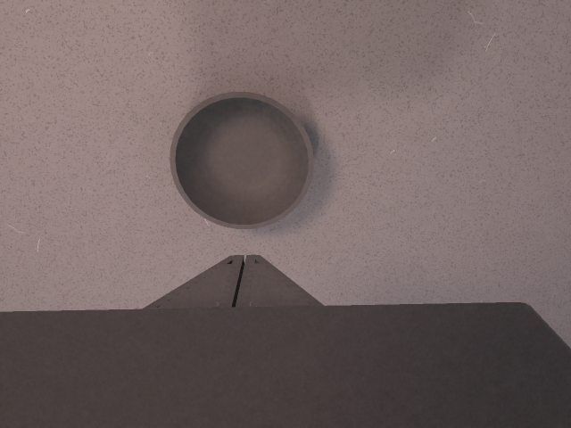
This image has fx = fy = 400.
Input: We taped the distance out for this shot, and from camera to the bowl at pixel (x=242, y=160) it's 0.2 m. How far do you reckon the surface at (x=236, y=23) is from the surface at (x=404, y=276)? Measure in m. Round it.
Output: 0.16
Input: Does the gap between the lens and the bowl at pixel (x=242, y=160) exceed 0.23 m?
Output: No.
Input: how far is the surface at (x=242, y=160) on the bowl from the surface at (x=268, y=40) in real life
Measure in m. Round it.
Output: 0.06
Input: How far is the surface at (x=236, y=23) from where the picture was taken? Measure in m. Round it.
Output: 0.18
